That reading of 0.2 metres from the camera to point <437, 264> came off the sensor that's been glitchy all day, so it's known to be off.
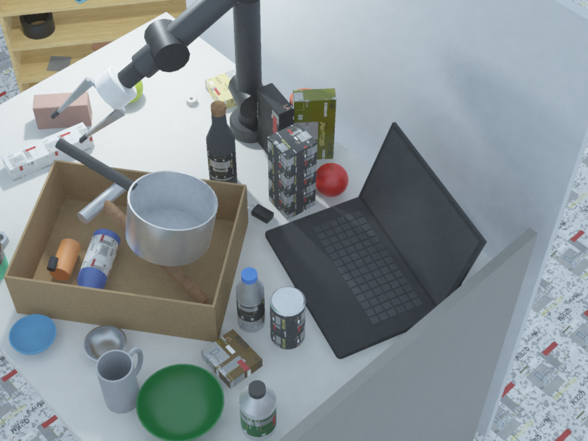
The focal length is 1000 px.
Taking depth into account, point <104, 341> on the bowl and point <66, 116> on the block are 0.6 metres apart.
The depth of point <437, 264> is 1.9 metres.
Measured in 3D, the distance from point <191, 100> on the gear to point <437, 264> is 0.7 metres.
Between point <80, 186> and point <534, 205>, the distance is 0.9 metres.
